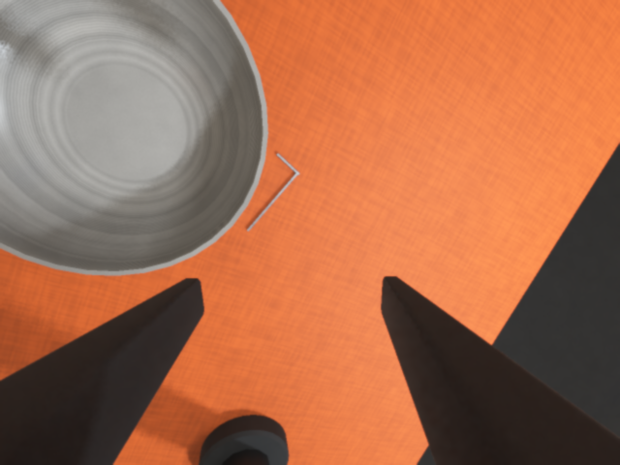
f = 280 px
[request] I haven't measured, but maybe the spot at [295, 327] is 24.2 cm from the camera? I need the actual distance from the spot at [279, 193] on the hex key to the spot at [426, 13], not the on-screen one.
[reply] 18.4 cm
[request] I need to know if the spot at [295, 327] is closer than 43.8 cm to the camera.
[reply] Yes
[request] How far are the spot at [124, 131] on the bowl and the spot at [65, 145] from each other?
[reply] 3.8 cm
